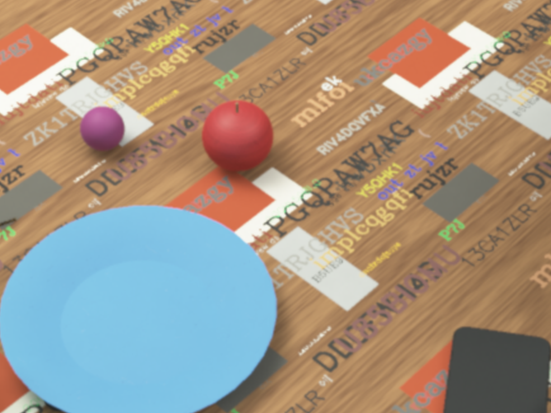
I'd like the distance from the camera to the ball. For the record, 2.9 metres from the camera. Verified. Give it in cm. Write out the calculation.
Distance ≈ 290.0 cm (your figure)
So the depth is 290.0 cm.
